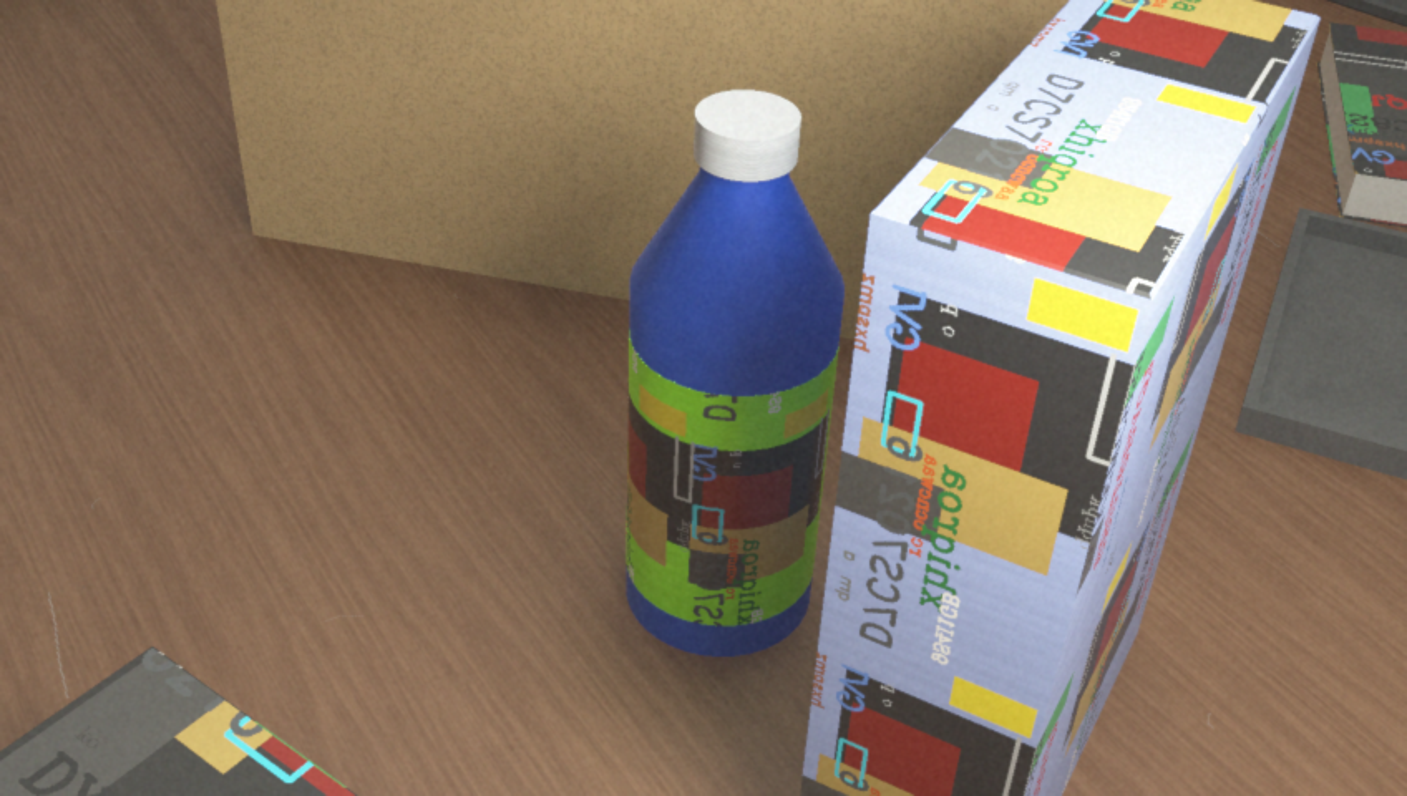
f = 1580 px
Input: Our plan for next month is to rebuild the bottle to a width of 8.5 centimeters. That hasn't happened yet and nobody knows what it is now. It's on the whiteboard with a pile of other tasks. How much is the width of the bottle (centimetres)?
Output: approx. 6.2 centimetres
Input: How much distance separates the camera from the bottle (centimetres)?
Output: approx. 46.5 centimetres
